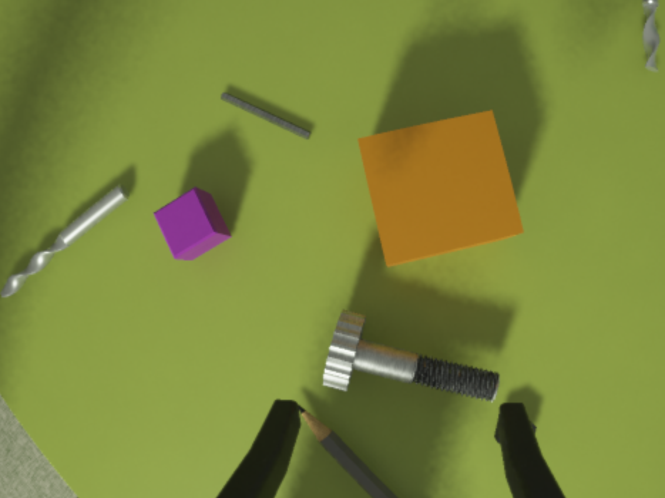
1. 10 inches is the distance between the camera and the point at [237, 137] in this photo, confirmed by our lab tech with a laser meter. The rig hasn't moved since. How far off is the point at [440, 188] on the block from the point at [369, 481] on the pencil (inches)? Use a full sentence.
The direct distance between the point at [369, 481] on the pencil and the point at [440, 188] on the block works out to 5.3 inches.
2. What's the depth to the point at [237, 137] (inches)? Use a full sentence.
Measured from the camera, the point at [237, 137] is 10 inches away.
